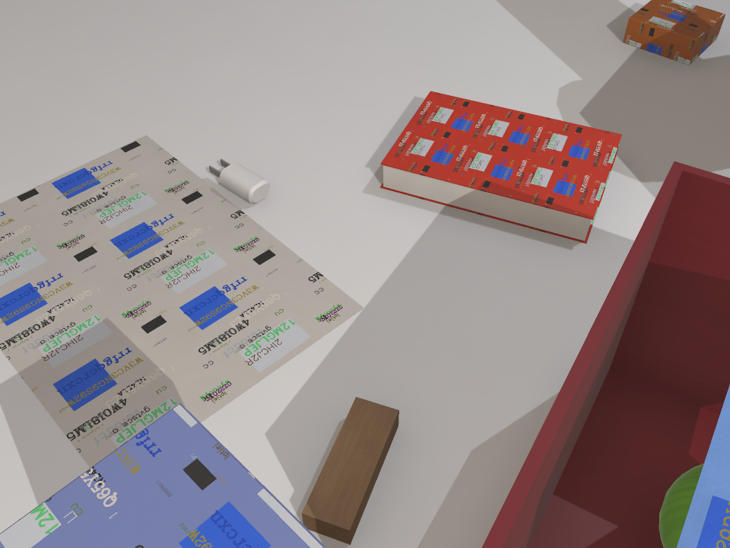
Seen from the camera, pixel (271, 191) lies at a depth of 64 centimeters.
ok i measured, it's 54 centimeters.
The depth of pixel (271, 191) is 54 centimeters.
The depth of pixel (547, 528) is 36 centimeters.
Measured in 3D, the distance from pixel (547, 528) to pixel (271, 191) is 30 centimeters.
